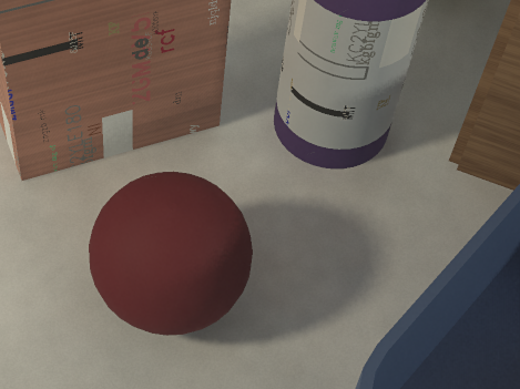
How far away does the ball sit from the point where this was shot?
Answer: 41.2 cm
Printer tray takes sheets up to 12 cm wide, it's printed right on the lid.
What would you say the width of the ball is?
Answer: 6.4 cm
